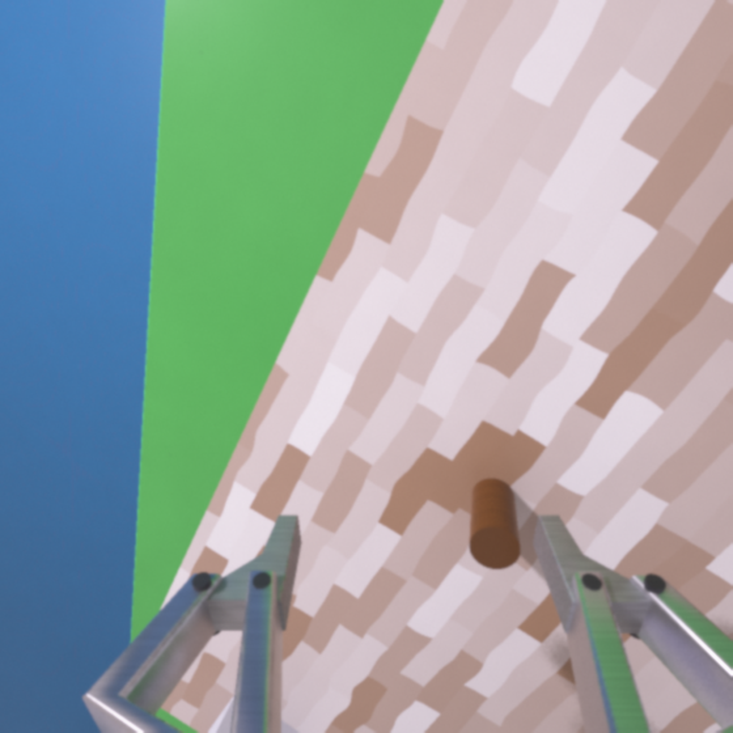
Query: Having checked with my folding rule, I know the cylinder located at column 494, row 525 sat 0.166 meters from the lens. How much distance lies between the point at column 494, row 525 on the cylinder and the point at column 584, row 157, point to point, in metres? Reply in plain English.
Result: 0.126 meters
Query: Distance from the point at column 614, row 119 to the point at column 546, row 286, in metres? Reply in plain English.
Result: It comes to 0.055 meters.
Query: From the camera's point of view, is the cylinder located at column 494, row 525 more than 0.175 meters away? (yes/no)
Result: no
